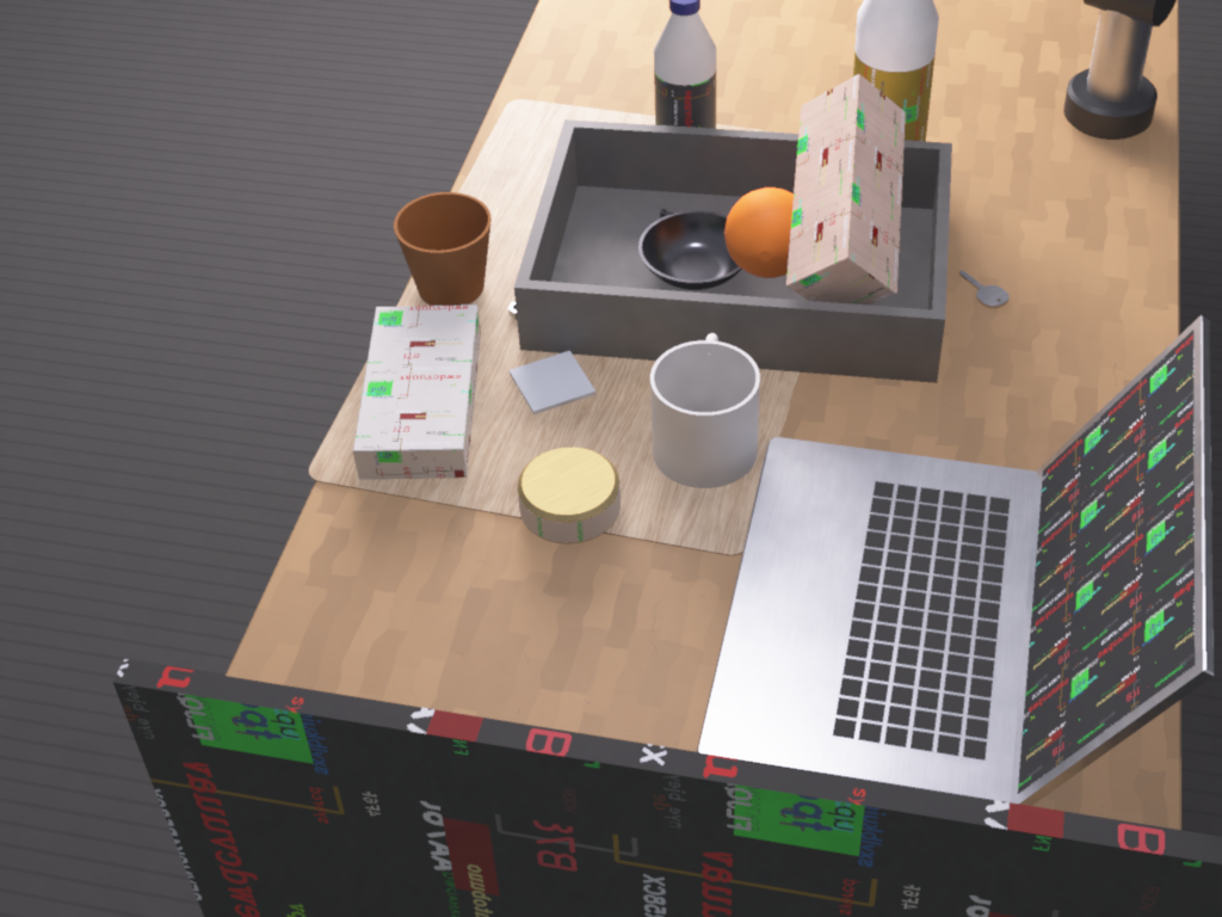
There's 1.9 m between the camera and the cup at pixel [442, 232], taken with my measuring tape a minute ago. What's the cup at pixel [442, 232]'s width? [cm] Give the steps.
Distance ≈ 190.0 cm (from the question)
Opposite edges: (401, 248), (487, 248)
Size in pixels = 487 − 401 = 86 px
Focal length ≈ 1760 px
Actual size = distance × size in pixels / focal length = 190.0 × 86 / 1760 = 9.3 cm
